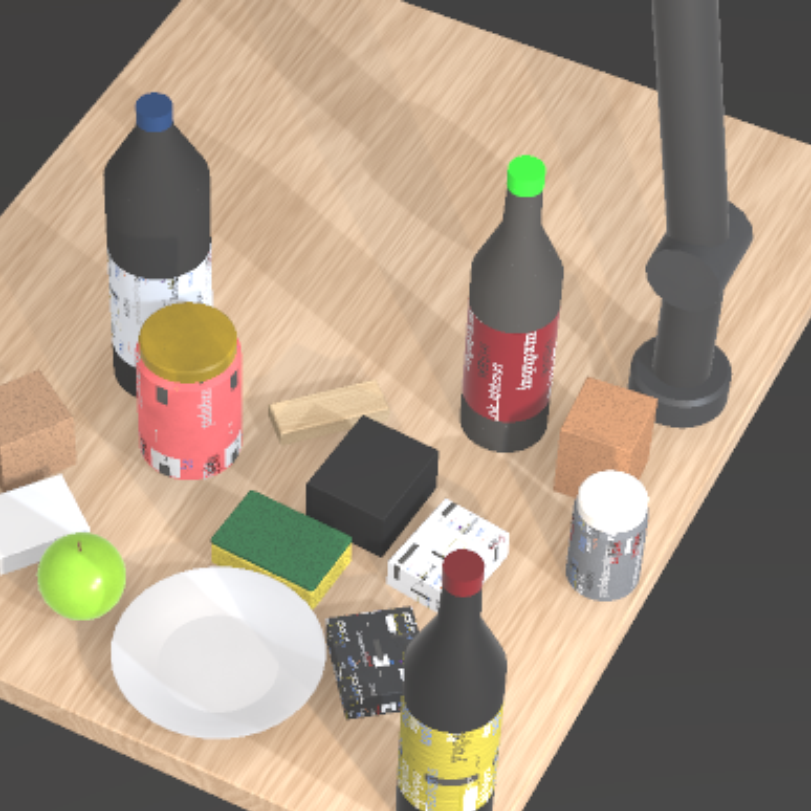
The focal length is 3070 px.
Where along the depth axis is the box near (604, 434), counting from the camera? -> 2.54 m.
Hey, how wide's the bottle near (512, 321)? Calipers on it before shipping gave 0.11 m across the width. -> 0.11 m.
